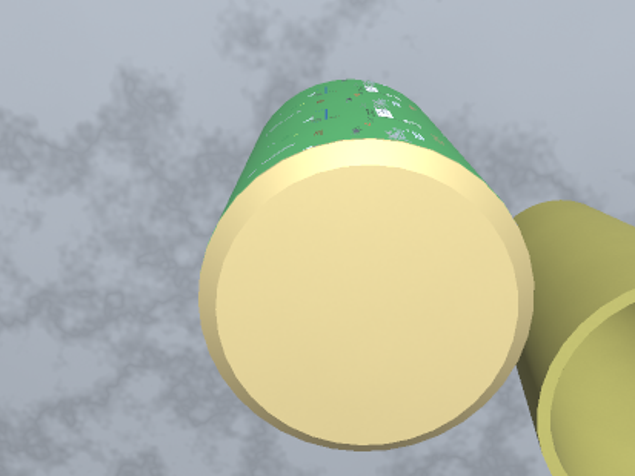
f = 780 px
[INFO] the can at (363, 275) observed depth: 14.8 centimetres
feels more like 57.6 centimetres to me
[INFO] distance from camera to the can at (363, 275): 14.8 centimetres
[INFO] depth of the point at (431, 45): 25.4 centimetres
